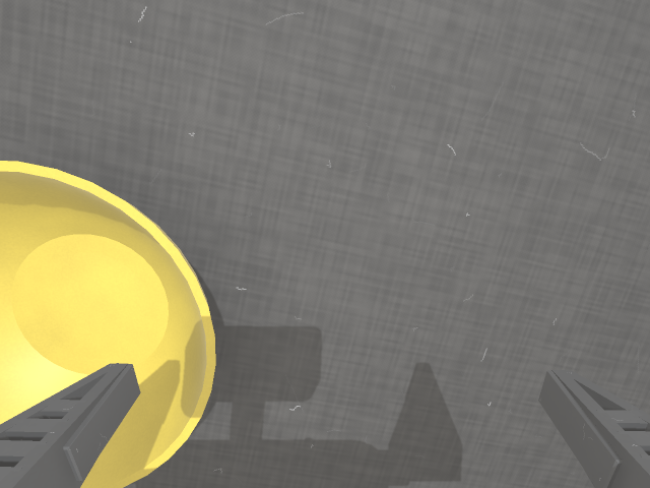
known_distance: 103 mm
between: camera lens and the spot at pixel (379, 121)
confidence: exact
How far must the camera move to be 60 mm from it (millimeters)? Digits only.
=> 43
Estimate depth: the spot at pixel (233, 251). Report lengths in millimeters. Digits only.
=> 108
